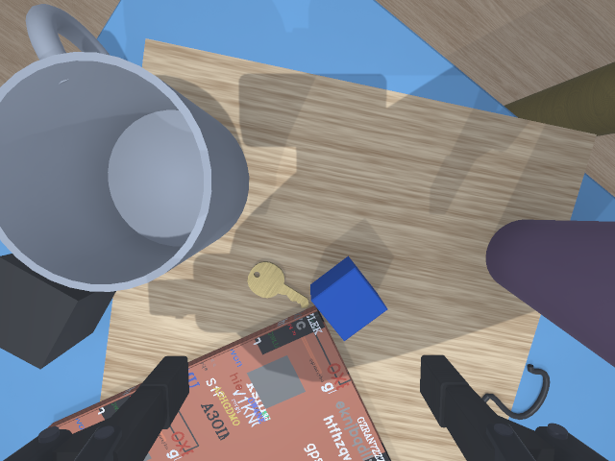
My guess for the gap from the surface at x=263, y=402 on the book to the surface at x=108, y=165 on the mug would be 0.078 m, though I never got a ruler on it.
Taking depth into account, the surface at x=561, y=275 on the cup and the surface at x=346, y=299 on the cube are 0.101 m apart.
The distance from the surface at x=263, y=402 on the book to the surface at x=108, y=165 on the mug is 0.18 m.
